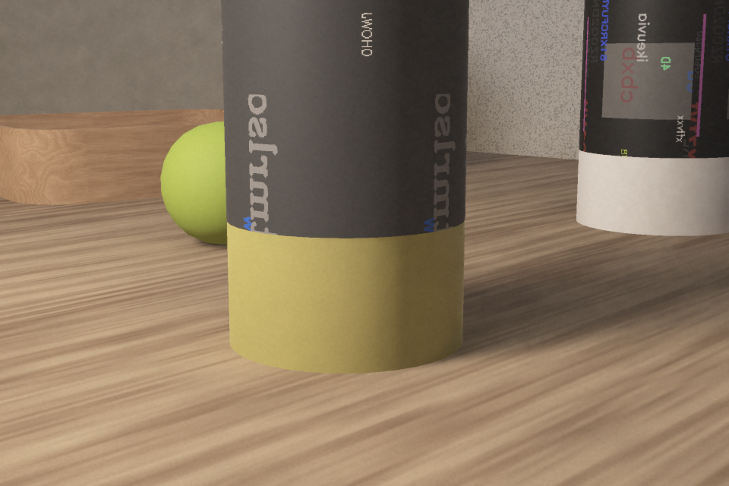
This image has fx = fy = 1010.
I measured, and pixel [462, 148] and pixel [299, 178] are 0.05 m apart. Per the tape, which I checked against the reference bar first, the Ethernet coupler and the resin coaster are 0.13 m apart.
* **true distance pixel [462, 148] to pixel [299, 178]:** 0.05 m.
